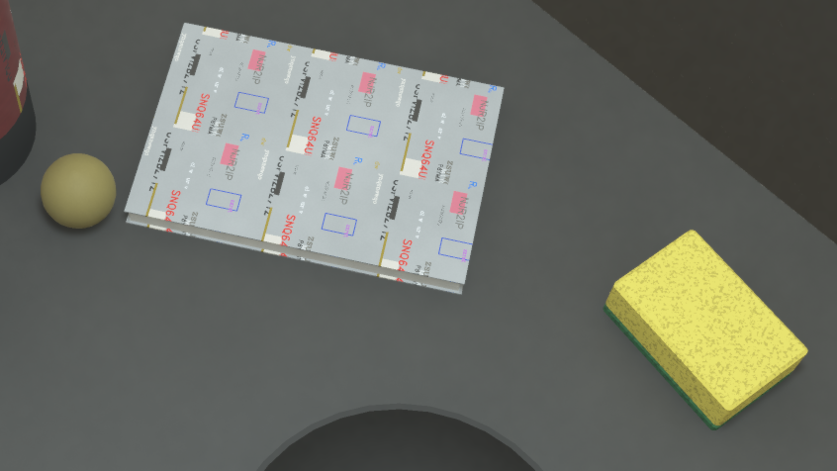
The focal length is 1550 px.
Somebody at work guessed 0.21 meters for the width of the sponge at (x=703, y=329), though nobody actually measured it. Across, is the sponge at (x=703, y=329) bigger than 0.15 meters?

no

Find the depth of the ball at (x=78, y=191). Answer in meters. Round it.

around 0.8 meters

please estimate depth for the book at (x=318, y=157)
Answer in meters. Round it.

around 0.84 meters

